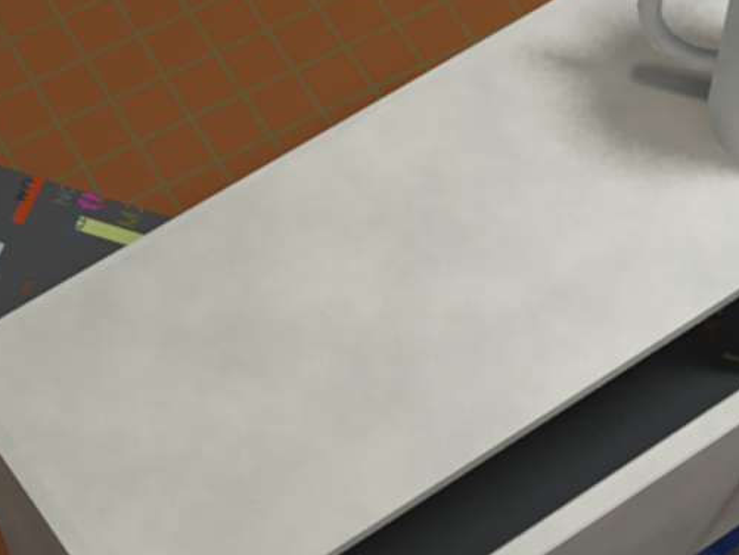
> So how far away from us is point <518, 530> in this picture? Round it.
Its depth is about 101 cm.
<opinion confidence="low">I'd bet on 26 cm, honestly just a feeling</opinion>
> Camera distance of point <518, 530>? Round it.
That's 101 cm.
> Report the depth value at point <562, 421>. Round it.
I'd say 104 cm.
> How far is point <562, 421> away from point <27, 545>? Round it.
That's roughly 25 cm.
